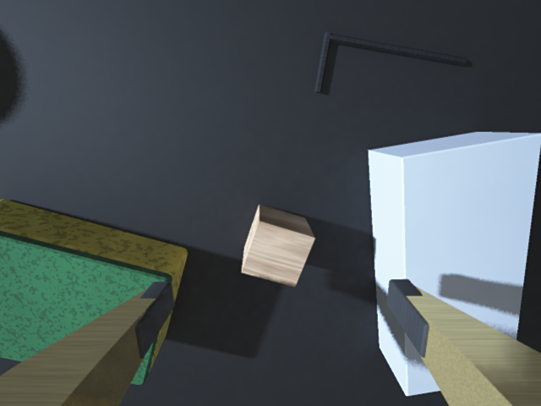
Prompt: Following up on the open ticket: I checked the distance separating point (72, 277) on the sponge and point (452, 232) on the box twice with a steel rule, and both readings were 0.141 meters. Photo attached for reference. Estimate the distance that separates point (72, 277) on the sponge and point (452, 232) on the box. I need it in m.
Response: The stated value is 0.141 meters.

